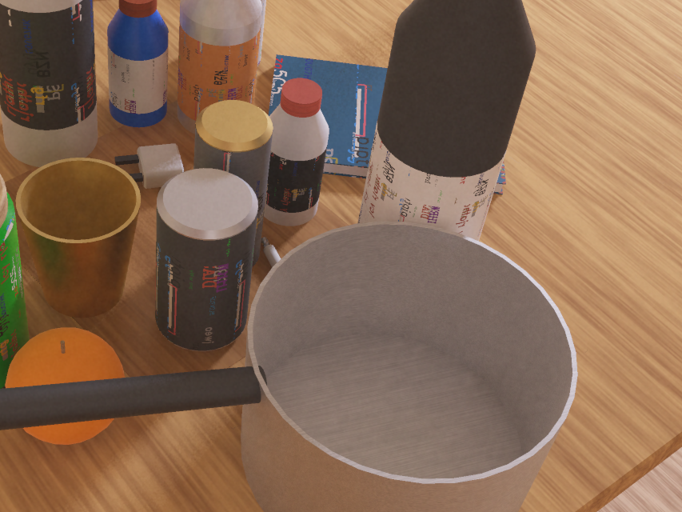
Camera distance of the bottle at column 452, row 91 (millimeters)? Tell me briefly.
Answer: Maybe 678 mm.
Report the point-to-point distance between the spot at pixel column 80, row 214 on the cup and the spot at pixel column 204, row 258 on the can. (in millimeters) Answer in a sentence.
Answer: It's about 140 mm.
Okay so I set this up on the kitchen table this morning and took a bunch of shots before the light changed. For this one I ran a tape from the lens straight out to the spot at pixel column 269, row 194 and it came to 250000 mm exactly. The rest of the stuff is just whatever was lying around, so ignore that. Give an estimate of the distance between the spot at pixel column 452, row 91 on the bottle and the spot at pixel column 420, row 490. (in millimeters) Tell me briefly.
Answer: About 234 mm.
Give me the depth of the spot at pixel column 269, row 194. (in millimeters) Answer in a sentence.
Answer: About 880 mm, going by the photo. Is 250000 mm a typo?
